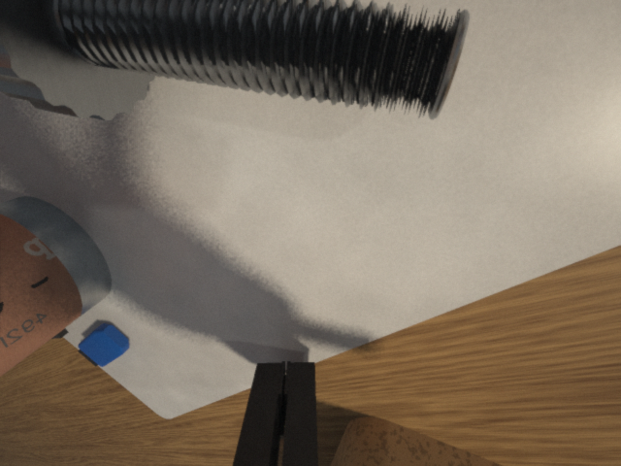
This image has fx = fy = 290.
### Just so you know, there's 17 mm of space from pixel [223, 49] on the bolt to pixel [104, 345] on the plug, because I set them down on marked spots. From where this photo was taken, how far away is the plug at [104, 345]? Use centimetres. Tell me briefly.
Maybe 15.7 cm.

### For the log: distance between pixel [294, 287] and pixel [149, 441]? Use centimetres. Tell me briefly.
My estimate is 22.9 cm.

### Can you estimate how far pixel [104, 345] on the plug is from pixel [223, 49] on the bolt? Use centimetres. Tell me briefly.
I think there's been a mix-up: it looks like 17 cm, not 17 mm.

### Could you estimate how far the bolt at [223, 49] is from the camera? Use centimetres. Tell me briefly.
4.9 cm.

